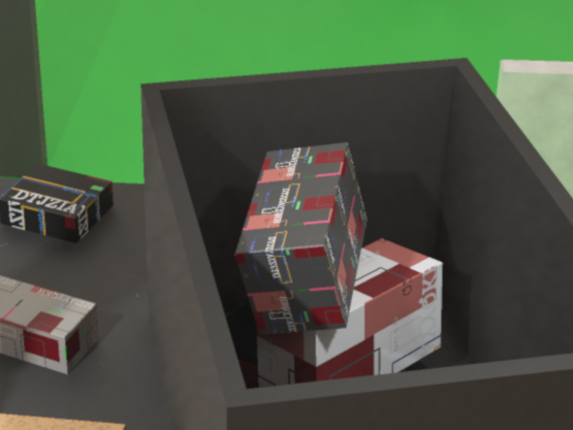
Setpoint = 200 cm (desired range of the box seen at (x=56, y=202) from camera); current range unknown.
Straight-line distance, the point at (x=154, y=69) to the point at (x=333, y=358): 225.3 cm.
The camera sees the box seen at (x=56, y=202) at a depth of 123.8 cm.
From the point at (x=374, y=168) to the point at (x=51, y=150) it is 181.7 cm.
